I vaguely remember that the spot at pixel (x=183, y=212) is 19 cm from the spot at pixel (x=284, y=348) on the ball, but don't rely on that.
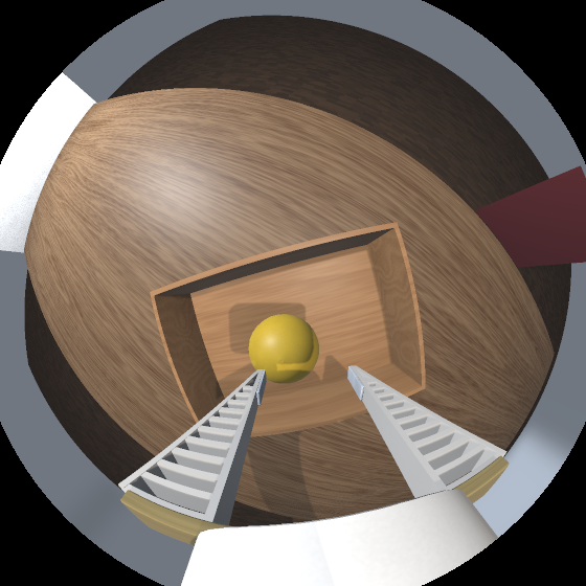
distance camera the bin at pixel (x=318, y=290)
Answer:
21.5 cm.
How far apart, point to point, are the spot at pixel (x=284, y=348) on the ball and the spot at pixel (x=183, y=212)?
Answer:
21.3 cm.
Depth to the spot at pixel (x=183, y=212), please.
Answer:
21.9 cm.
